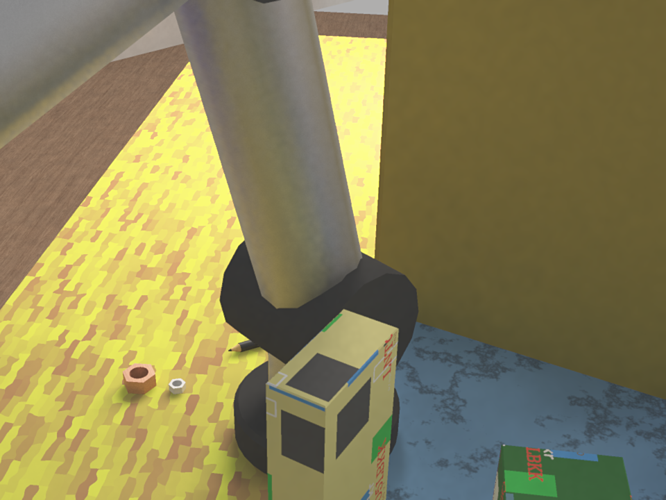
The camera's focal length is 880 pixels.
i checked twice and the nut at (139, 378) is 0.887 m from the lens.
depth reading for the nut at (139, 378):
0.887 m
